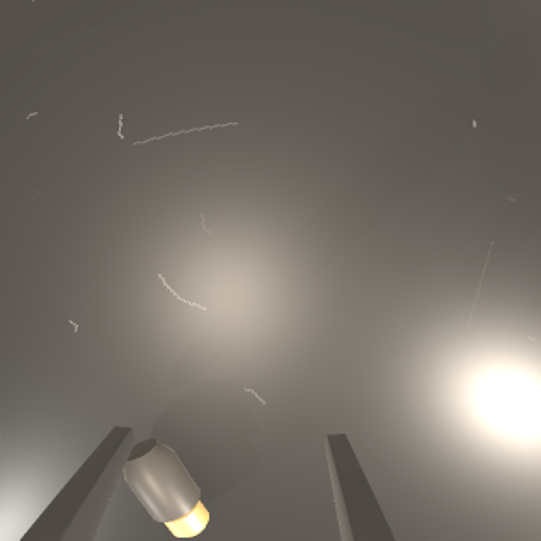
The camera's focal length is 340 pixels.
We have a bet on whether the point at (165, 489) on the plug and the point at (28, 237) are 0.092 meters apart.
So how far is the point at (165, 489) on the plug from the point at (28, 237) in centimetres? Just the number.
10.8
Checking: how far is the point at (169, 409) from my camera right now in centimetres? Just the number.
11.9
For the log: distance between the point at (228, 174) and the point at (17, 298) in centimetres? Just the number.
9.8
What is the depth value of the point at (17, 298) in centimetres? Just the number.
11.3
